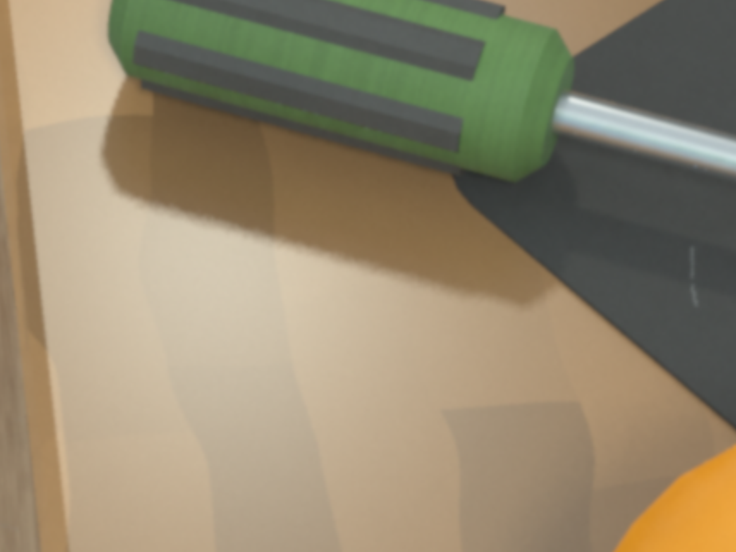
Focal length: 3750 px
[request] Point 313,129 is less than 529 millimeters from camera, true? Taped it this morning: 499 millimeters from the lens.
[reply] yes
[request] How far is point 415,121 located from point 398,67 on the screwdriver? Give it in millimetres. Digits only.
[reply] 7
